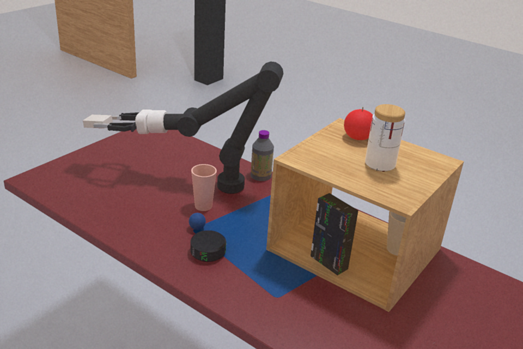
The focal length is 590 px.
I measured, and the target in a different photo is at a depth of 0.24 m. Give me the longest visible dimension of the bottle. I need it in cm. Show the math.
Depth ≈ 168.6 cm
Edge pixels: (260, 180), (264, 130)
Apparent size = √((264 − 260)² + (180 − 130)²) = 50 px
Physical size = depth × apparent size ÷ focal length = 168.6 × 50 ÷ 590 = 14.3 cm
